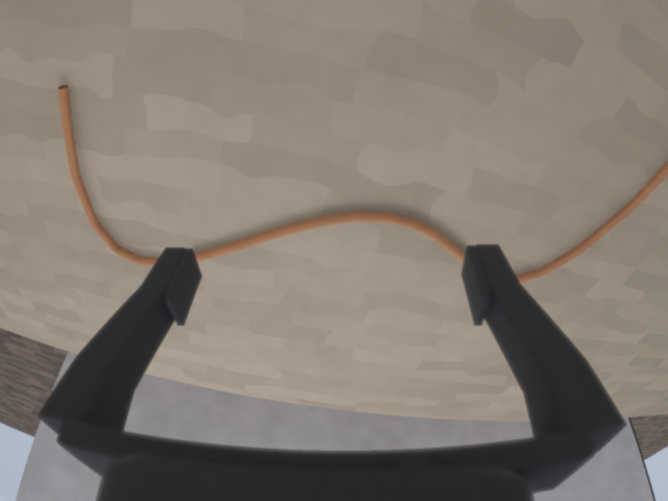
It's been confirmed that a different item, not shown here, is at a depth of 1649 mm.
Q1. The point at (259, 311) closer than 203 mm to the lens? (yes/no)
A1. No.

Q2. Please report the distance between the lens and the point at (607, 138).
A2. 160 mm.

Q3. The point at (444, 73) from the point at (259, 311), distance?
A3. 182 mm.

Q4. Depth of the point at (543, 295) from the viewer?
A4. 239 mm.

